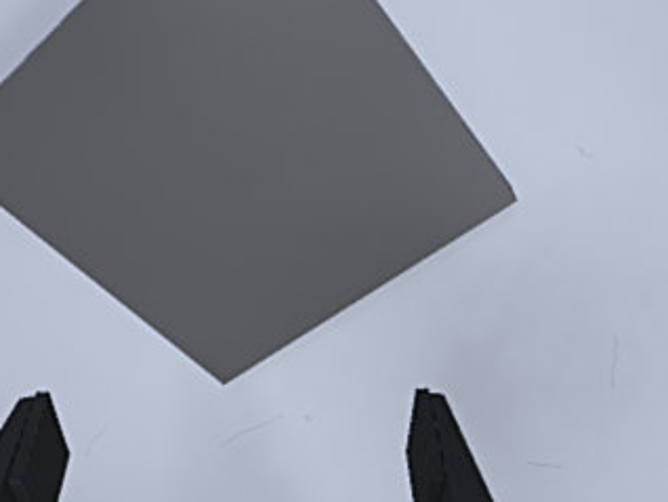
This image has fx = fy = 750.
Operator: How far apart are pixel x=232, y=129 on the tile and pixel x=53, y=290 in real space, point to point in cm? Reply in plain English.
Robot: Taking depth into account, pixel x=232, y=129 on the tile and pixel x=53, y=290 are 8cm apart.
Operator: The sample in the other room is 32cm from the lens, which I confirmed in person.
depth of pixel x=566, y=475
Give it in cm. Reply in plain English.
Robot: Seen from the camera, pixel x=566, y=475 lies at a depth of 27cm.
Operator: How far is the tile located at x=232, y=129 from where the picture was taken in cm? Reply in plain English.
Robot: Seen from the camera, the tile located at x=232, y=129 lies at a depth of 18cm.
